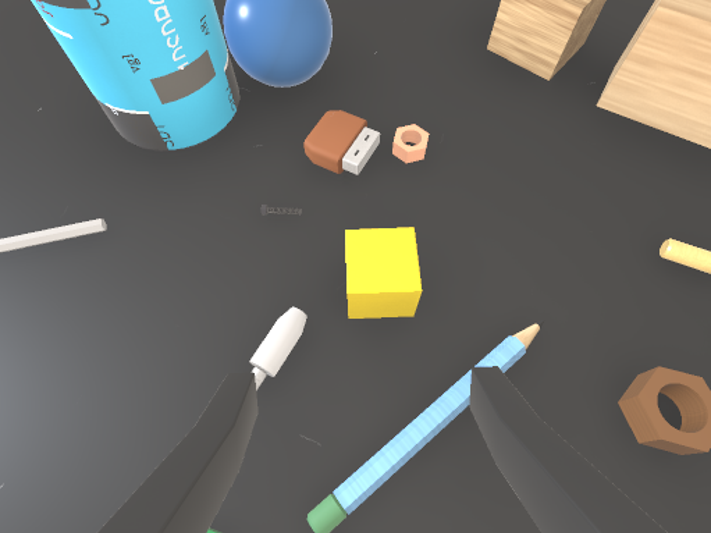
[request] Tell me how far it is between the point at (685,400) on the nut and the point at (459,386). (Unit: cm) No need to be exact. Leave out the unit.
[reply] 8
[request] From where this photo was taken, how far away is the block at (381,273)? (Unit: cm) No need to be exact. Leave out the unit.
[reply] 16
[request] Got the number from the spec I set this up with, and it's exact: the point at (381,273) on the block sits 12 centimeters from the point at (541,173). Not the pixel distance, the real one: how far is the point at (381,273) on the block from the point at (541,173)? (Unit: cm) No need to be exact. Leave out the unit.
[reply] 12
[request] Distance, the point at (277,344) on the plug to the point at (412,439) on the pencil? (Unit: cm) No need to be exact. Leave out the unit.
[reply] 6
